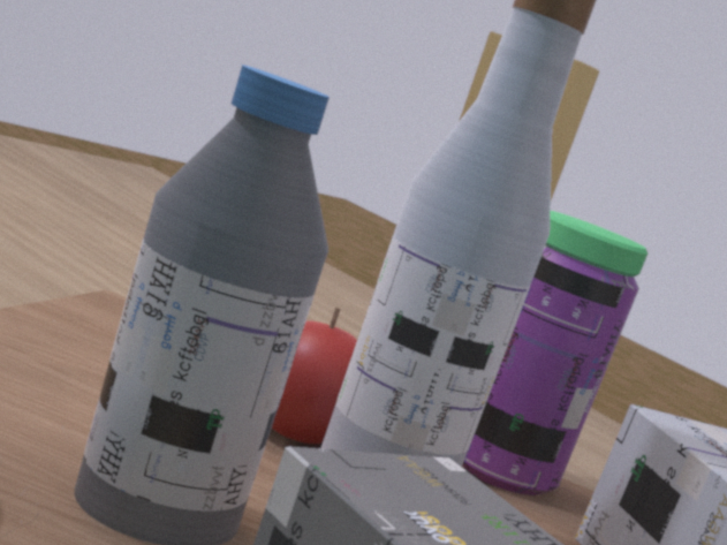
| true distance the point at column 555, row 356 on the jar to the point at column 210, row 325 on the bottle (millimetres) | 226 |
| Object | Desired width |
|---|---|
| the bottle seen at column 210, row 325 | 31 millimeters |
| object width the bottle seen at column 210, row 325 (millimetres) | 58 |
